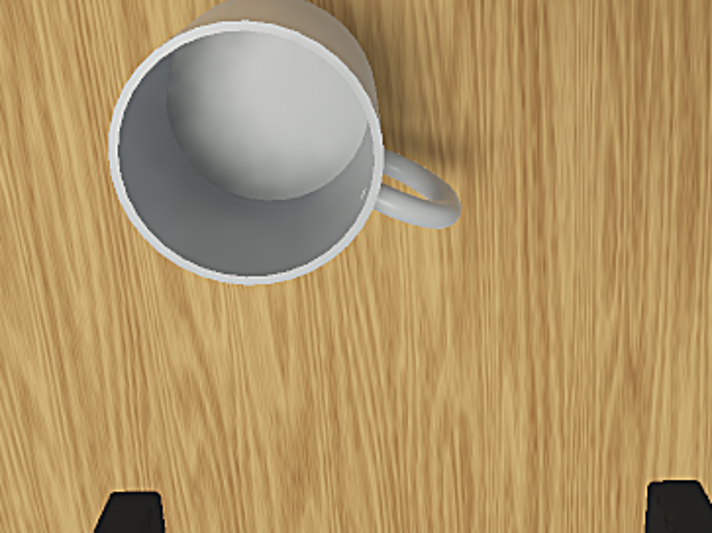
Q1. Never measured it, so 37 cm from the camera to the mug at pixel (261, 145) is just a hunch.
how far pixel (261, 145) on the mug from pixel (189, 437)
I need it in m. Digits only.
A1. 0.149

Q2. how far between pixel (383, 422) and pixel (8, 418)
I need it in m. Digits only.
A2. 0.175

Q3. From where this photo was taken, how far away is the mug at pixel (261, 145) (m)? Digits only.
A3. 0.371

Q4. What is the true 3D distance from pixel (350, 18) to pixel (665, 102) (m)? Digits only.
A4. 0.137

